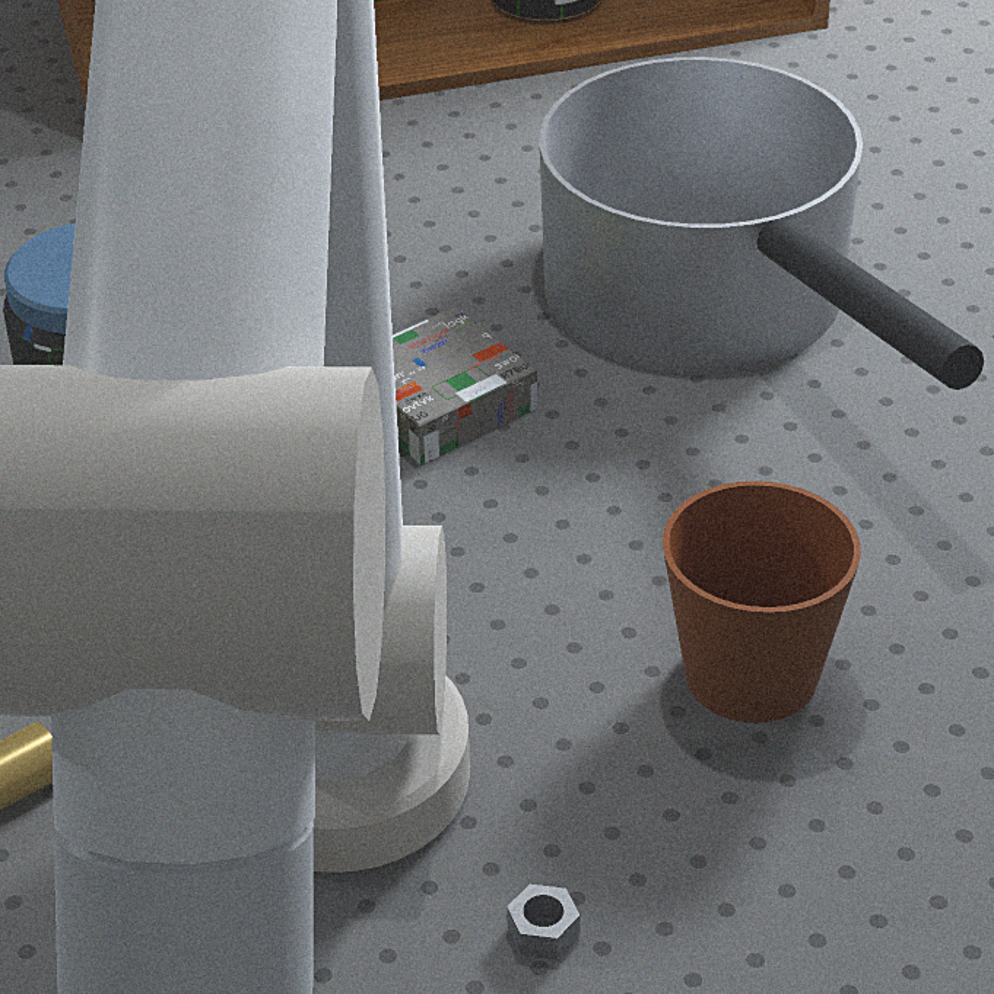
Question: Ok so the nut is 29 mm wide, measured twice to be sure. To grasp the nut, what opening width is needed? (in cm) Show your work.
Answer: Physical span = 2.9 cm (from the question)
So the width is 2.9 cm.
